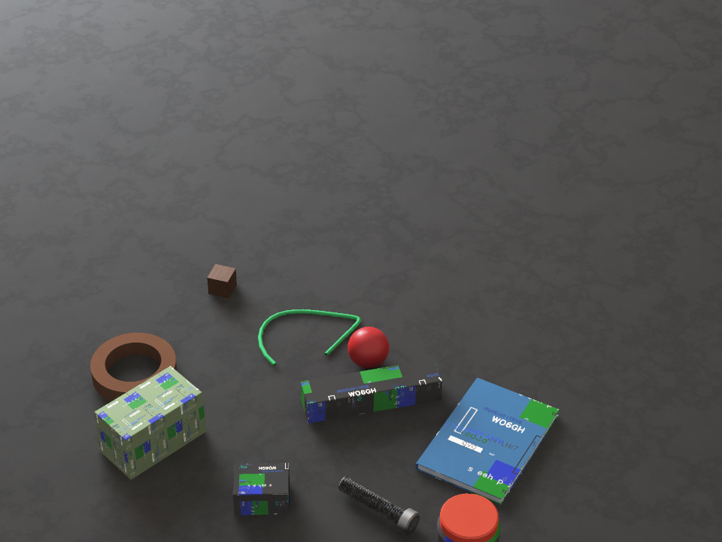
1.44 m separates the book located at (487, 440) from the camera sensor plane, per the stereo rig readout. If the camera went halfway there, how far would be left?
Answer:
0.72 m
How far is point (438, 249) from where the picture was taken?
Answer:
1.66 m
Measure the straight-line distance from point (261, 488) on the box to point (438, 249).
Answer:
0.4 m
